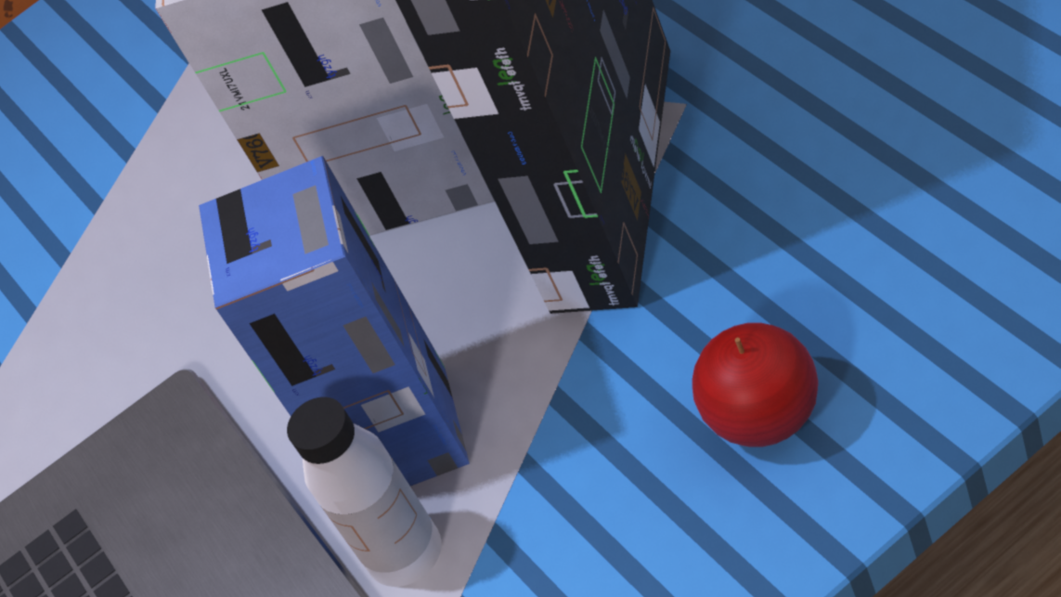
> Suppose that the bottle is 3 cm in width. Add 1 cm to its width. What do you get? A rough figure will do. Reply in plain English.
That comes to 4 cm.
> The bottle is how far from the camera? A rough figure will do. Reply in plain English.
The bottle is at a depth of 72 cm.
